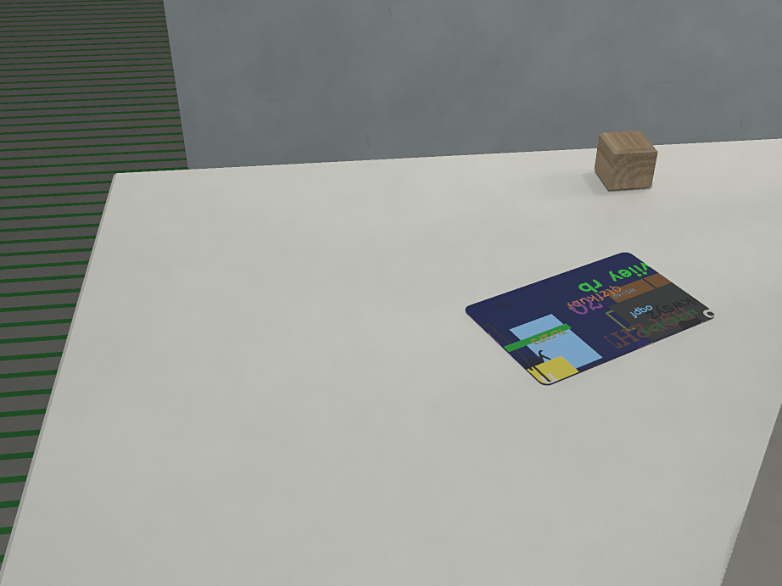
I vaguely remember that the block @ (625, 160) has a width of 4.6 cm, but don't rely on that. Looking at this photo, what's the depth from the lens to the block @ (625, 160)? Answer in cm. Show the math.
Actual size ≈ 2.9 cm
Opposite edges: (595, 162), (656, 158)
Apparent size = √((656 − 595)² + (162 − 158)²) = 61 px
Focal length ≈ 900 px
Depth = focal length × actual size / apparent size = 900 × 2.9 / 61 = 42.8 cm
